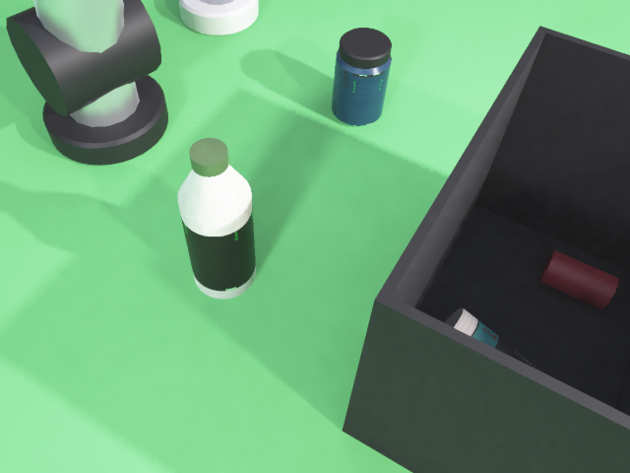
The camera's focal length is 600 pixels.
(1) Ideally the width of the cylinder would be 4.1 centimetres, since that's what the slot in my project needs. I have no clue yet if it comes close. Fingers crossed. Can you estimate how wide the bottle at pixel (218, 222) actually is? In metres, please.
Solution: approximately 0.058 metres
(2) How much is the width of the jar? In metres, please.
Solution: approximately 0.058 metres
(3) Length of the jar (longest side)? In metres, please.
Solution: approximately 0.11 metres
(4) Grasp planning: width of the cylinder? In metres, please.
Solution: approximately 0.032 metres
